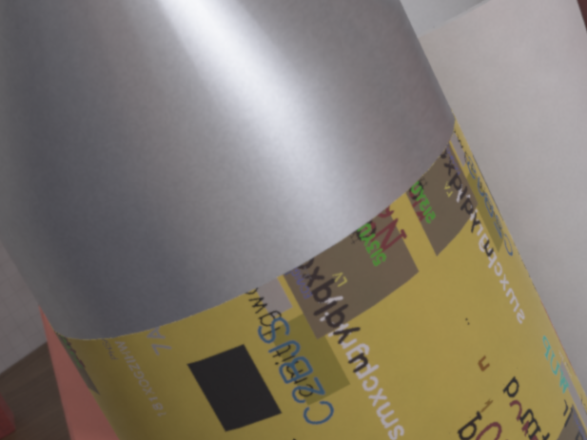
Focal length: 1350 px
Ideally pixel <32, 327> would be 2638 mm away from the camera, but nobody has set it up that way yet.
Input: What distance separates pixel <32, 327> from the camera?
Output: I'd estimate 3045 mm.
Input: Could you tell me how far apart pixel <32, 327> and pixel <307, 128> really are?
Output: roughly 2942 mm
